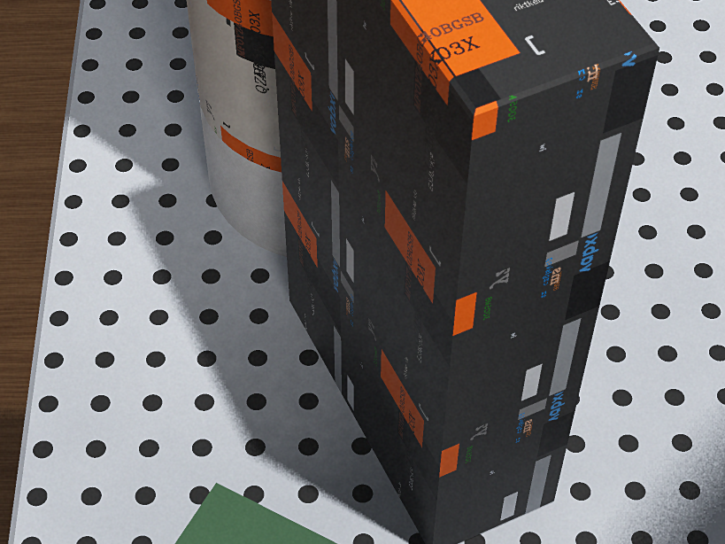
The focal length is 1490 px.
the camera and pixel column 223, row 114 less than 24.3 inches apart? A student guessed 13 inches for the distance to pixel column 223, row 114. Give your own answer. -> yes
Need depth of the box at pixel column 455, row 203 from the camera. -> 11.1 inches
